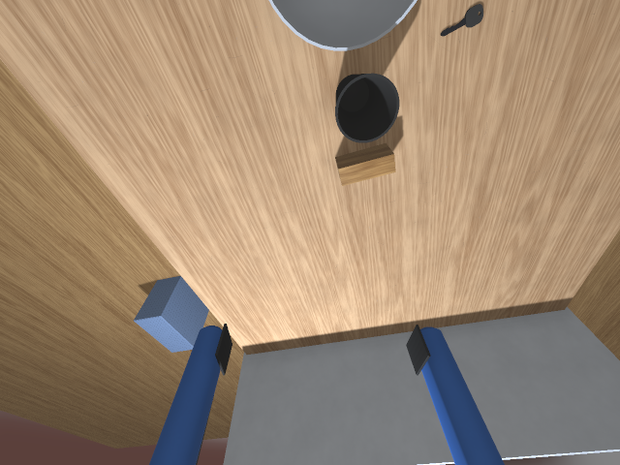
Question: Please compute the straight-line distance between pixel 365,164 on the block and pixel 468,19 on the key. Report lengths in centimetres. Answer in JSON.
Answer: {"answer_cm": 21.2}

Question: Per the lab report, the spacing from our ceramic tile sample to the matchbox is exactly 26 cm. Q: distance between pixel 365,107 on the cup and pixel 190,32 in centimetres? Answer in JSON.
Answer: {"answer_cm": 25.1}

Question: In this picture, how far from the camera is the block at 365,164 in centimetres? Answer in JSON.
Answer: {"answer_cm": 38.4}

